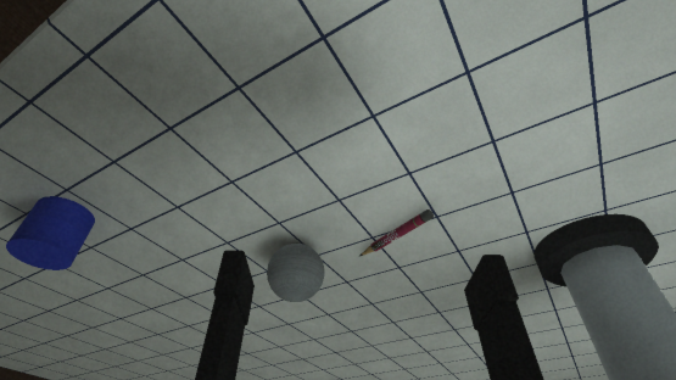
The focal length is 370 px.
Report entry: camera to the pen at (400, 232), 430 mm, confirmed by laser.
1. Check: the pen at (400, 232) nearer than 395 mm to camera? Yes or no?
no
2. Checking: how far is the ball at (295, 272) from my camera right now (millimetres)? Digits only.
415
